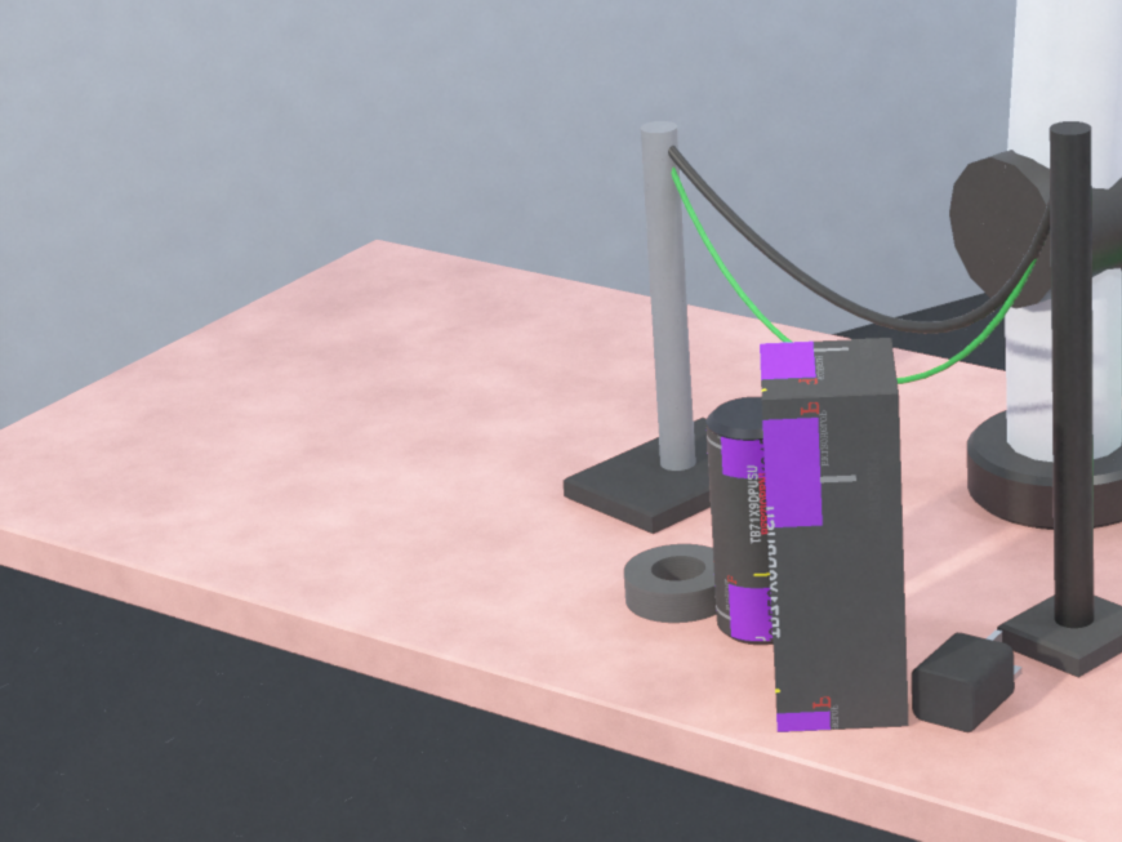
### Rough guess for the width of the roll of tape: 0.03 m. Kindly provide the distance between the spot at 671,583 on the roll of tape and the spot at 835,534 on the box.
0.2 m

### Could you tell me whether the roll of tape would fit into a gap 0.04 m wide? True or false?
False

